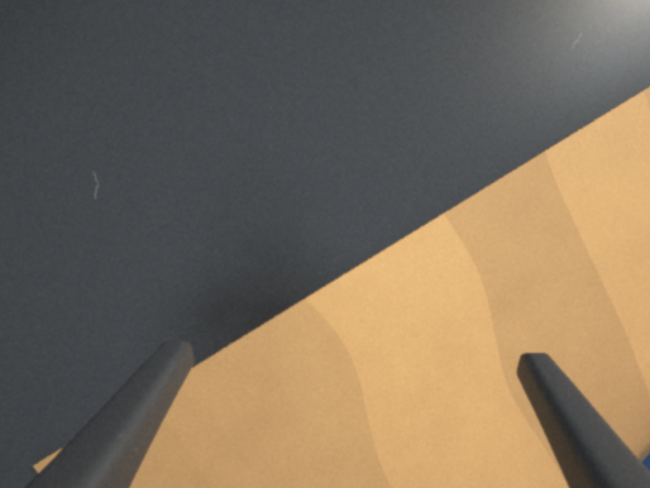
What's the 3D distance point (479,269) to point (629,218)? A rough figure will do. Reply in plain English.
Roughly 3 inches.
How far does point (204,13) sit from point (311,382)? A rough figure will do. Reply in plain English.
About 5 inches apart.
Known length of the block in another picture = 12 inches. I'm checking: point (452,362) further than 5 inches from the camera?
Yes.
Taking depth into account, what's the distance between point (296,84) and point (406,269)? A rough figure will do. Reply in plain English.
That's roughly 3 inches.
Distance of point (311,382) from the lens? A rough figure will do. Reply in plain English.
I'd say 6 inches.
